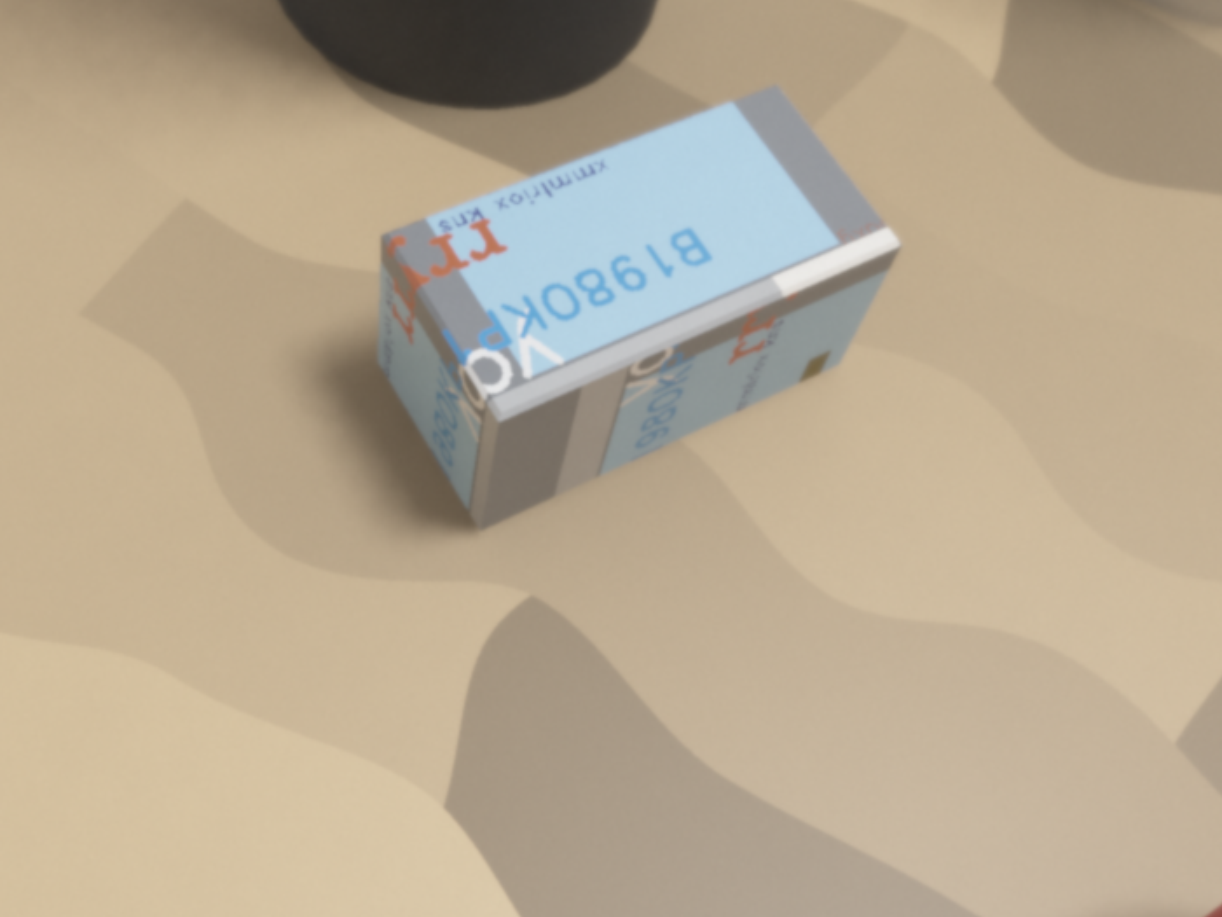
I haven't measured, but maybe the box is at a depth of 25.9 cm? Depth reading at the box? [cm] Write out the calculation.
Physical size ≈ 7.8 cm
Opposite edges: (400, 397), (856, 185)
Size in the image = √((856 - 400)² + (397 - 185)²) = 503 px
Focal length ≈ 1510 px
Distance from the camera = focal length · physical size / size in the image = 1510 · 7.8 / 503 = 23.4 cm
